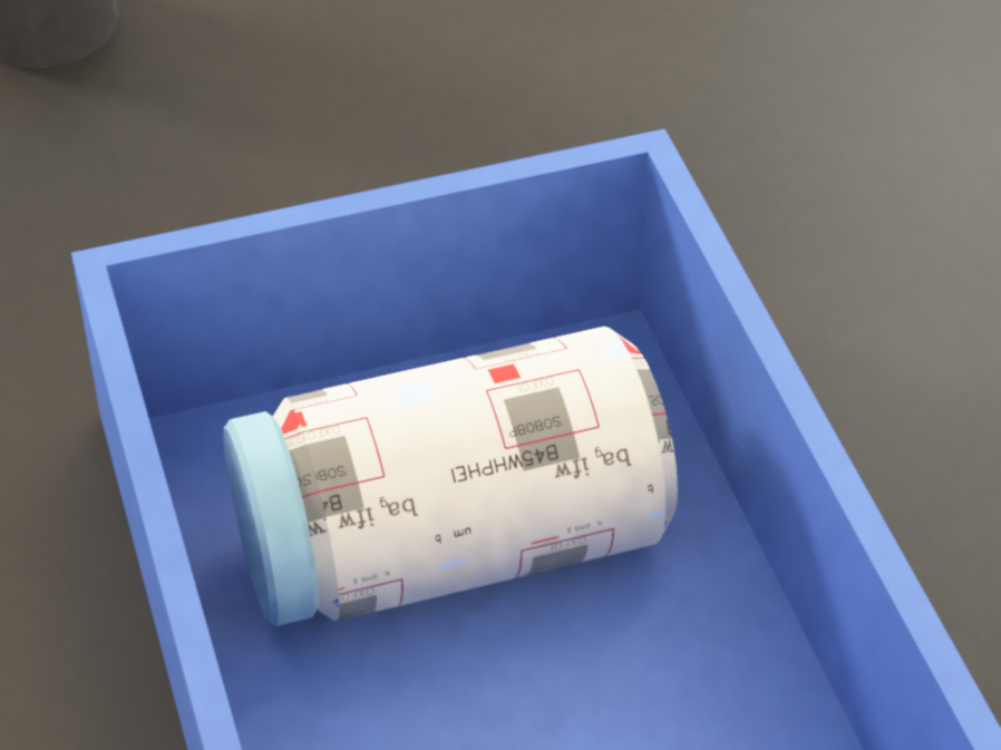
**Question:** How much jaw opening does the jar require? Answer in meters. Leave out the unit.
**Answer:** 0.068

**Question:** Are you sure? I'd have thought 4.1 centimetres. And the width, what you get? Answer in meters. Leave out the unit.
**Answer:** 0.068

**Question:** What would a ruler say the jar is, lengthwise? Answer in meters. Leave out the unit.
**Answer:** 0.133

